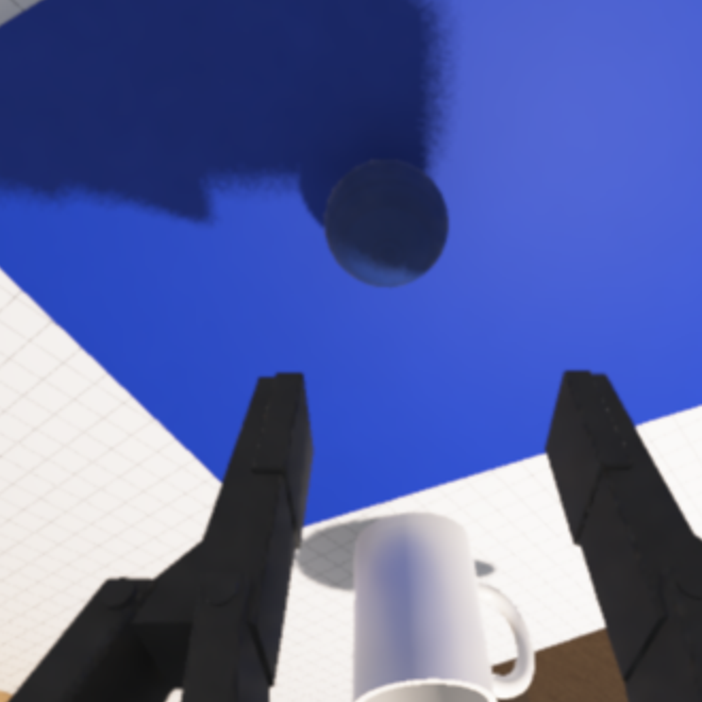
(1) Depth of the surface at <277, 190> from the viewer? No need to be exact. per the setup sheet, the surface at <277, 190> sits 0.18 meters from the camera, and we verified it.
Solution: 0.18 meters
